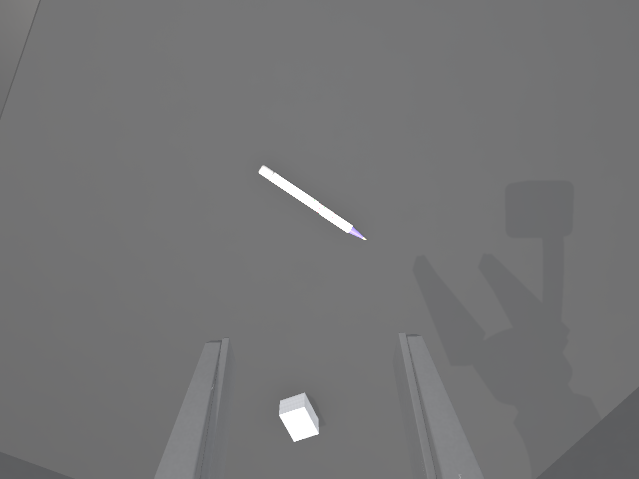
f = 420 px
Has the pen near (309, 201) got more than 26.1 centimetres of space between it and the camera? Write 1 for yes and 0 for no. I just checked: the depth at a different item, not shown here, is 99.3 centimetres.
1
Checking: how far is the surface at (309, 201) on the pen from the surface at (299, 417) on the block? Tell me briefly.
I get 22.4 centimetres.
